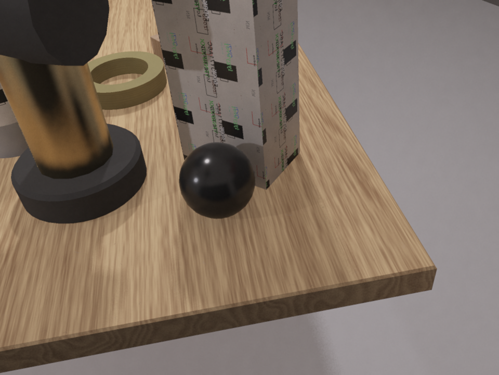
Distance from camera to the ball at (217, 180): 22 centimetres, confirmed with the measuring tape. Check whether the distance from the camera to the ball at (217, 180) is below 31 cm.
Yes.
